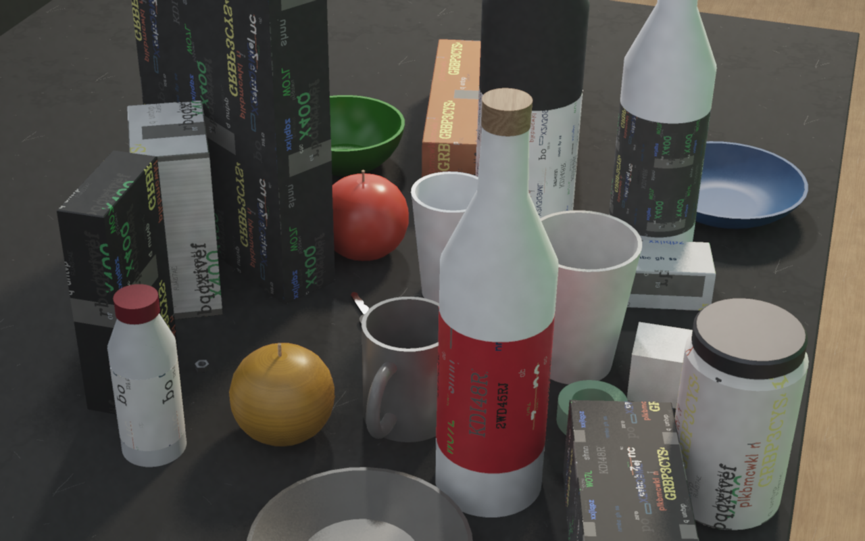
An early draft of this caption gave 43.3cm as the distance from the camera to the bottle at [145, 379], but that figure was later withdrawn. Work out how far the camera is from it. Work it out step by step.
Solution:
Physical size ~ 4.6 cm
Edges: (111, 379), (178, 371)
Size in the image = sqrt((178 - 111)**2 + (379 - 371)**2) = 67 px
Focal length ~ 1380 px
Depth = focal length * physical size / size in the image = 1380 * 4.6 / 67 = 94.7 cm
